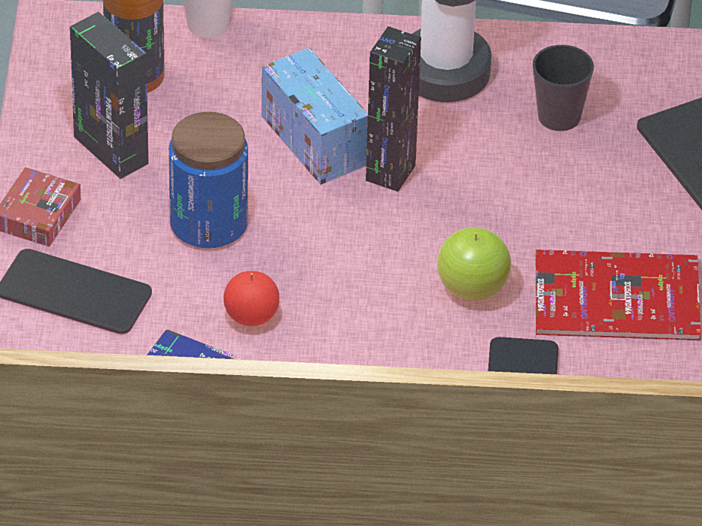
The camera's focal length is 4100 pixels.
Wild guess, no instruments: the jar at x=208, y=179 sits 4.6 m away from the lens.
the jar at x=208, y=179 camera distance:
4.5 m
